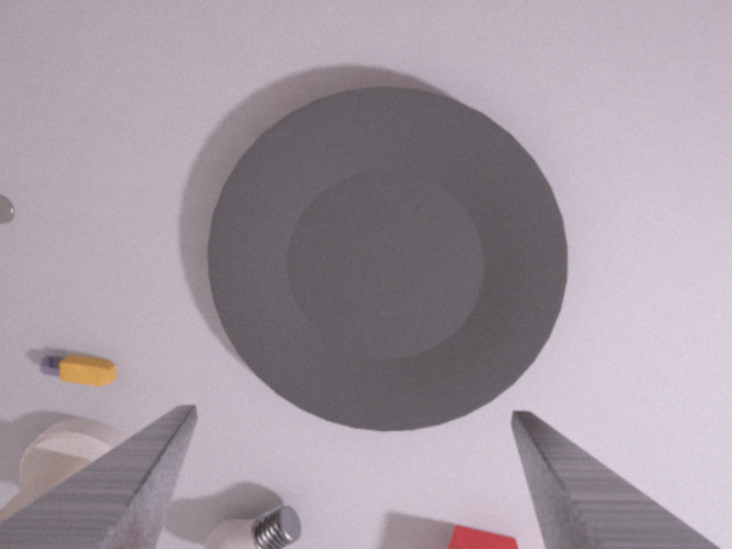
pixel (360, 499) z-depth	38.7 centimeters
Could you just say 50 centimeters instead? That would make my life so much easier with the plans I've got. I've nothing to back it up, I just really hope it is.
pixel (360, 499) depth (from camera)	38.7 centimeters
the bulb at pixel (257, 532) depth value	36.7 centimeters
